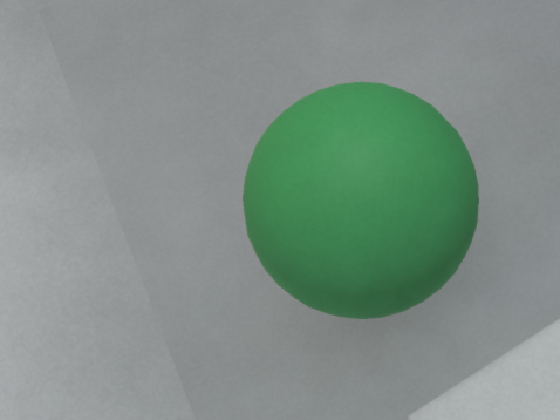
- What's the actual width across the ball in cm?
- about 4.2cm
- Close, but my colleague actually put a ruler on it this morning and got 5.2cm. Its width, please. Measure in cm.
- 5.2cm
